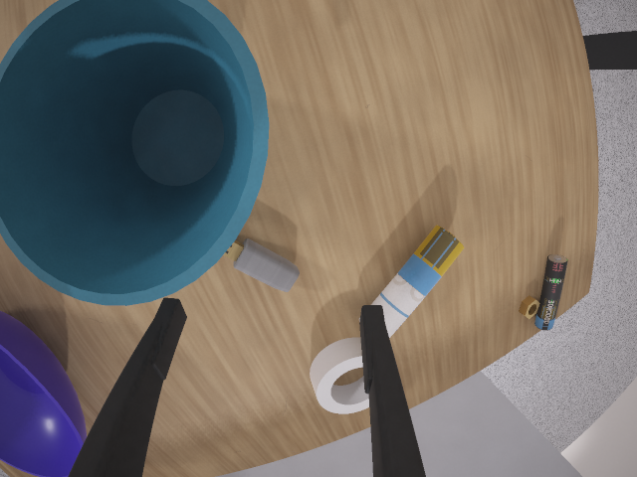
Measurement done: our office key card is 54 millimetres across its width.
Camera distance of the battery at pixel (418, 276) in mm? 166 millimetres
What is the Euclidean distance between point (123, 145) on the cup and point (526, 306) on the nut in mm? 285 millimetres
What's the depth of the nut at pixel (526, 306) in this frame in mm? 218 millimetres
